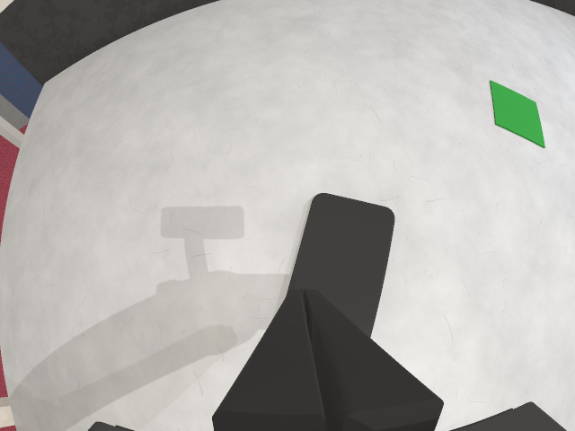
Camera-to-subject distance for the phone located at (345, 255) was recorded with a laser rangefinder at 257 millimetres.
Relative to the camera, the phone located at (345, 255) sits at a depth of 257 millimetres.
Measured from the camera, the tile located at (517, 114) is 298 millimetres away.
